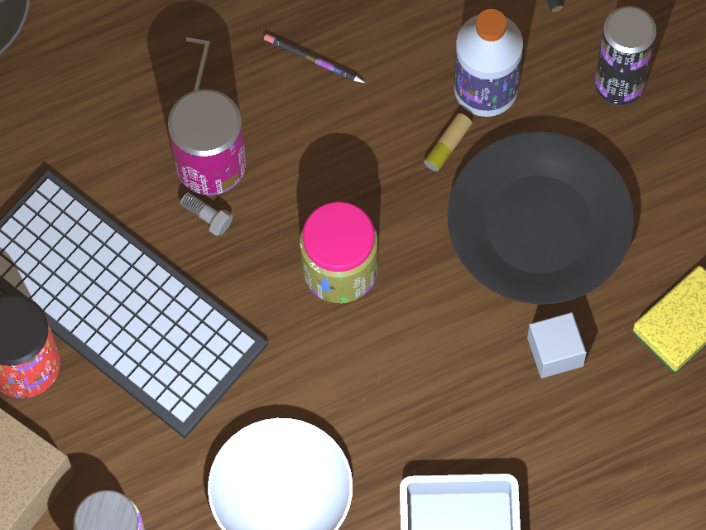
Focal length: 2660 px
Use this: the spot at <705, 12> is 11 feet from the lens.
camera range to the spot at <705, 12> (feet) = 11
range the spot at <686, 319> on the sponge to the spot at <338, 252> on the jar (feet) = 1.4
